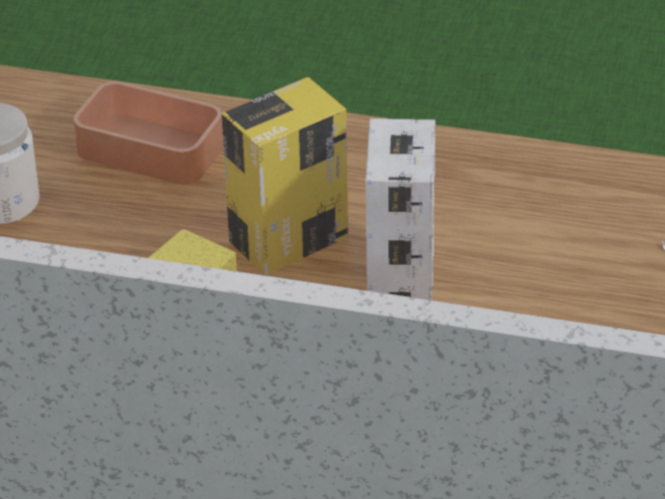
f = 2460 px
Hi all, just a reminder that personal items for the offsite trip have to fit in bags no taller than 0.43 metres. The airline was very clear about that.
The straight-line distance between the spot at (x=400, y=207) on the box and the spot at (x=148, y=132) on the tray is 0.39 metres.
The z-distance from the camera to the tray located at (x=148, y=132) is 2.53 metres.
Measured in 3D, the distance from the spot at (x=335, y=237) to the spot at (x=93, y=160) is 0.28 metres.
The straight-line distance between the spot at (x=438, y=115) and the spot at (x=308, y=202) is 1.74 metres.
